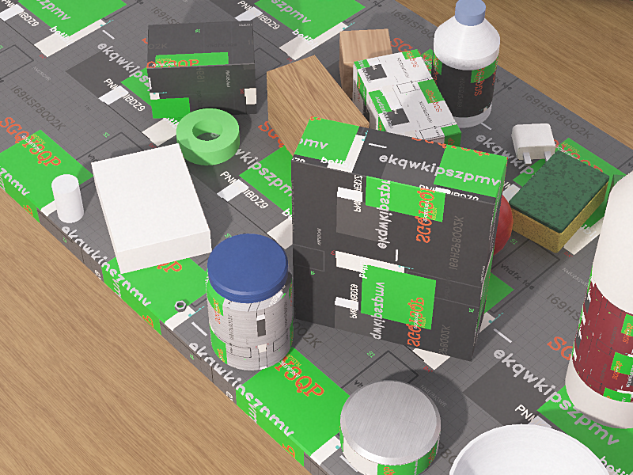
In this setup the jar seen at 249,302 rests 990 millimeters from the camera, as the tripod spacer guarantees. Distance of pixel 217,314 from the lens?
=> 1013 millimeters.
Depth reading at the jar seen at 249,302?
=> 990 millimeters.
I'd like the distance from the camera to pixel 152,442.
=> 1840 millimeters.
